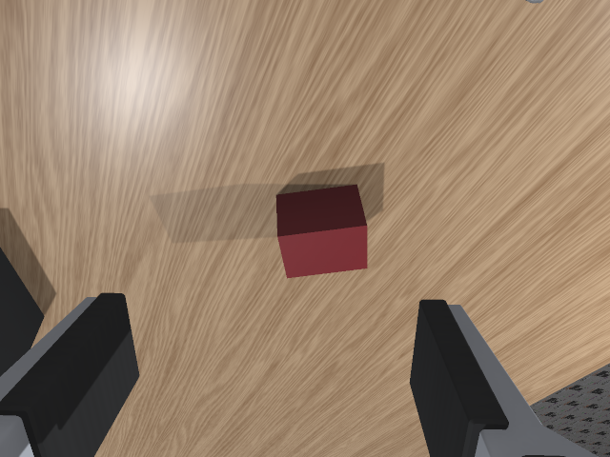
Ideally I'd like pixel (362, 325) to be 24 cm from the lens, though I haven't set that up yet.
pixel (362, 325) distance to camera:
32.8 cm
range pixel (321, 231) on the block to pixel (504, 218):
12.2 cm
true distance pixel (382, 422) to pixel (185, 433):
22.1 cm
